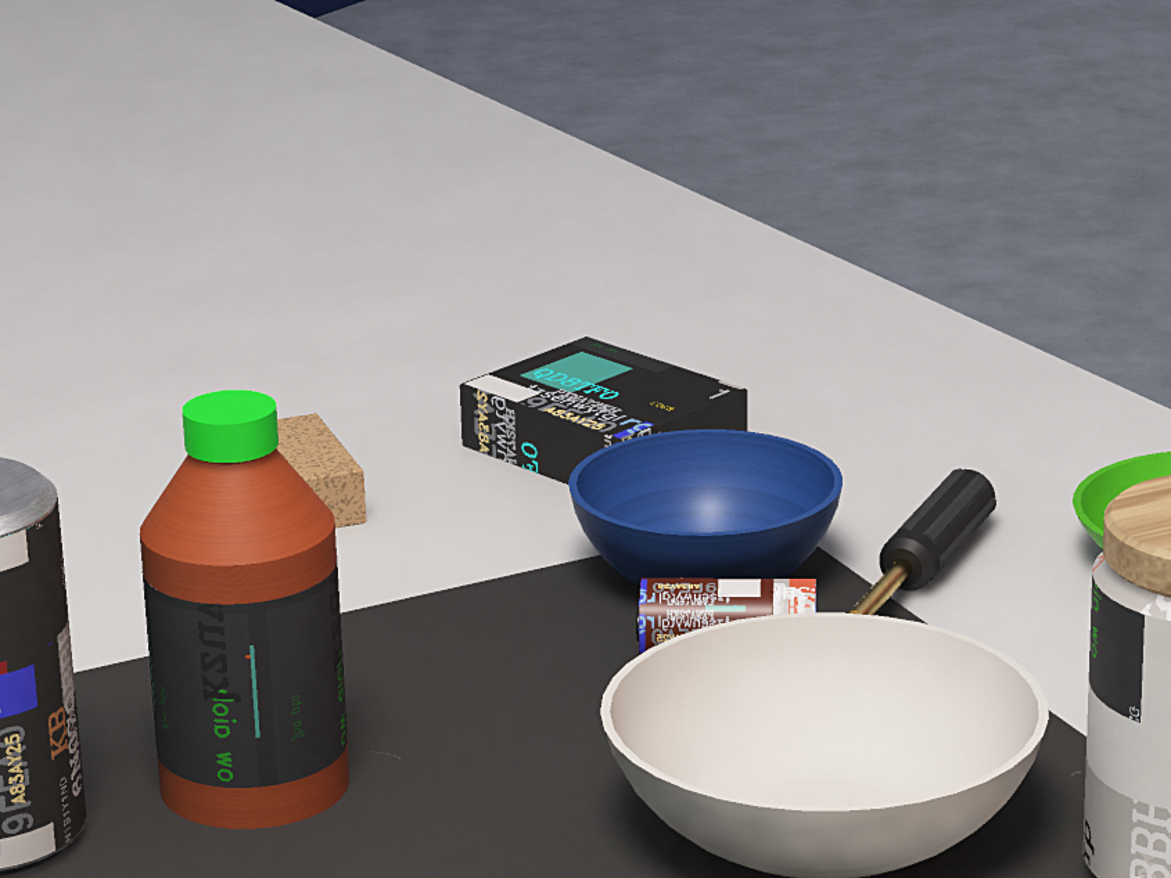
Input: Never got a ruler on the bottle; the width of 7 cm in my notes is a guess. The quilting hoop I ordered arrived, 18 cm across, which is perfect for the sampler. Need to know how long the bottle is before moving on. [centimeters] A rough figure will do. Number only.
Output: 14
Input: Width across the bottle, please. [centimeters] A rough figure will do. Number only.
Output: 6
